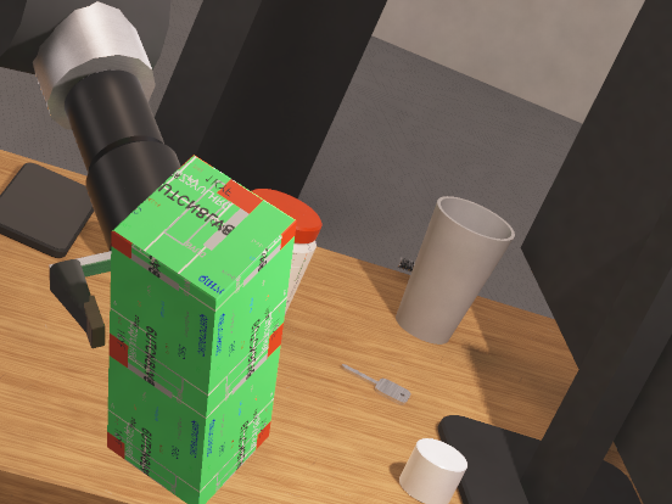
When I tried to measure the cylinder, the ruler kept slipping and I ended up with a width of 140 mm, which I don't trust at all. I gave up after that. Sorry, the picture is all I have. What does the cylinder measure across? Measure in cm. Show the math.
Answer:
Depth ≈ 162.6 cm
Opposite edges: (408, 460), (457, 484)
Apparent size = √((457 − 408)² + (484 − 460)²) = 55 px
Focal length ≈ 2230 px
Physical size = depth × apparent size / focal length = 162.6 × 55 / 2230 = 4.0 cm
